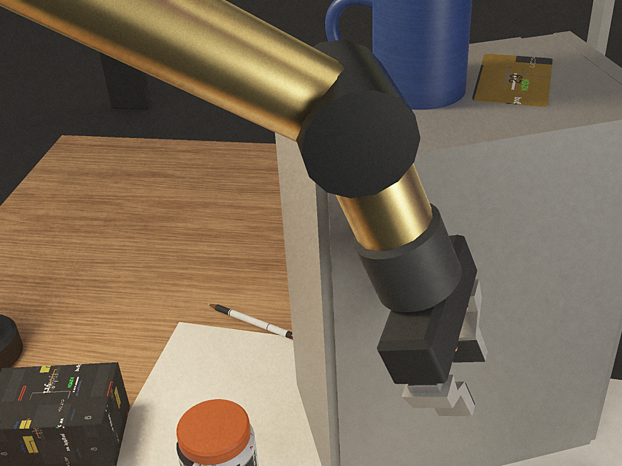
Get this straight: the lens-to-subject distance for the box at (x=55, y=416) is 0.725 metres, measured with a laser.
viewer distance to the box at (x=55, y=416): 0.725 metres
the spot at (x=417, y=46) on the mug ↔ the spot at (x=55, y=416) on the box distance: 0.467 metres
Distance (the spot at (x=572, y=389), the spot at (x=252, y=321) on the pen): 0.37 metres
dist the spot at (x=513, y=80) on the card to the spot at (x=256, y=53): 0.306 metres
